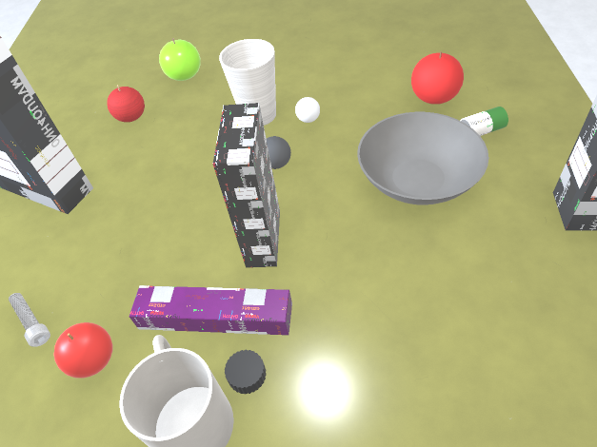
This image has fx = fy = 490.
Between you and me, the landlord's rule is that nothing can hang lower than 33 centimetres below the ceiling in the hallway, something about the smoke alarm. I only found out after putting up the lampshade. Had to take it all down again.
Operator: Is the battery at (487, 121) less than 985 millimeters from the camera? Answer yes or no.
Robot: yes
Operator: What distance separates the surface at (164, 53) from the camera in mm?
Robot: 862 millimeters
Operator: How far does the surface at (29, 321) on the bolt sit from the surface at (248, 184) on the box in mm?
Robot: 323 millimeters
